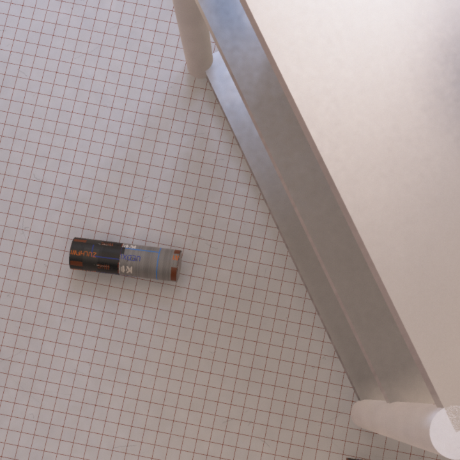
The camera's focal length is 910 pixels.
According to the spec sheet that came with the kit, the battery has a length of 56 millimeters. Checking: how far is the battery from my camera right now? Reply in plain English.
461 millimeters.

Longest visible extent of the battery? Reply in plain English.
It's 56 millimeters long.

